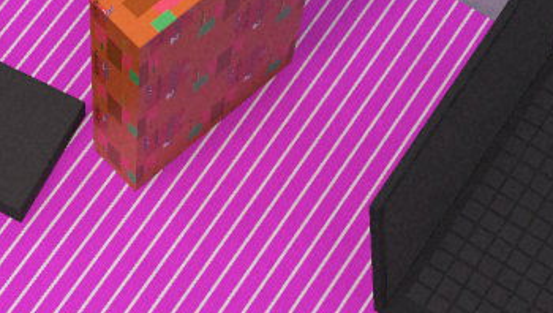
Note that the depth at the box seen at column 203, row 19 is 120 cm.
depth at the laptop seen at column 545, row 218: 141 cm
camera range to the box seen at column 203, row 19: 120 cm
